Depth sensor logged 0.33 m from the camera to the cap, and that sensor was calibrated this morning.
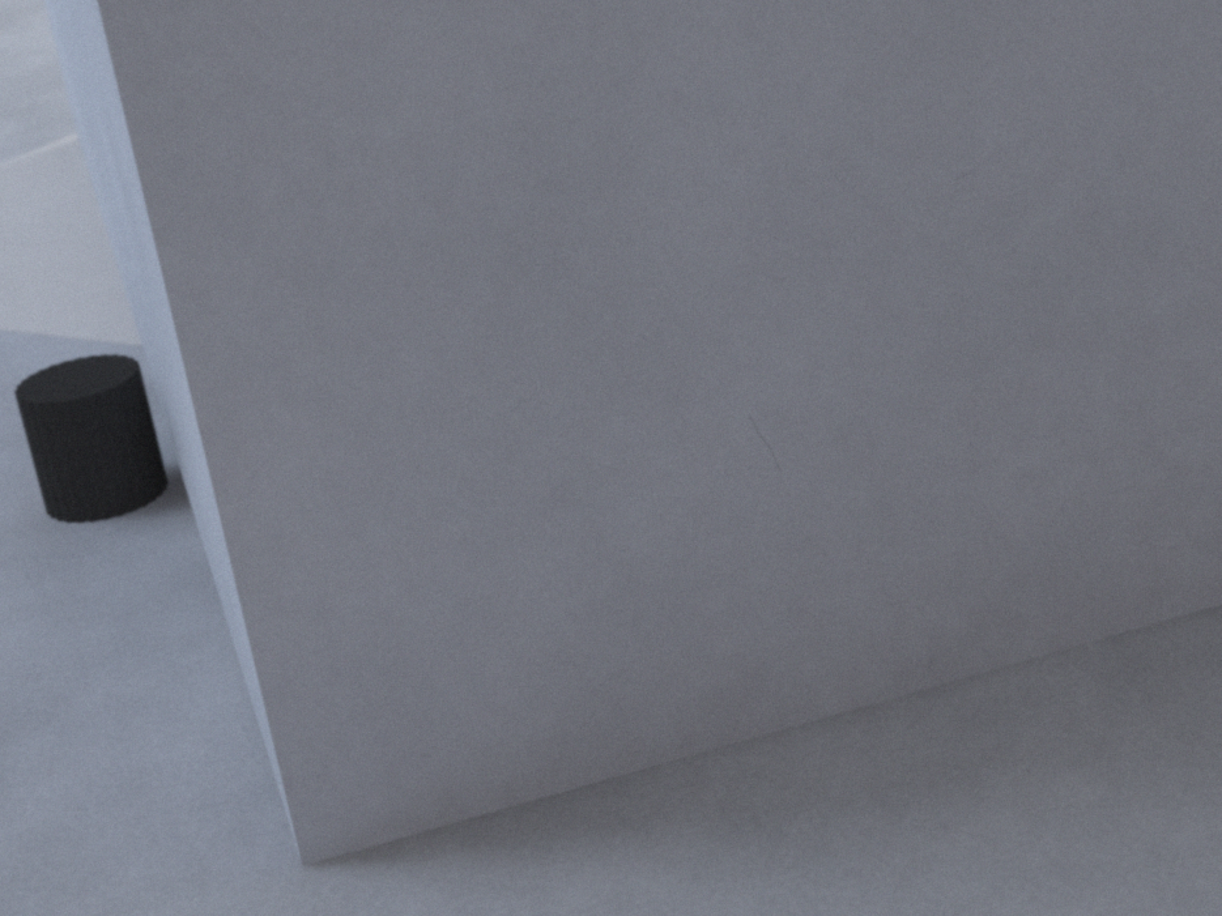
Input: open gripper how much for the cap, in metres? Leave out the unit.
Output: 0.017
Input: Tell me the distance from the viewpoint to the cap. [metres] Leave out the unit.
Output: 0.33
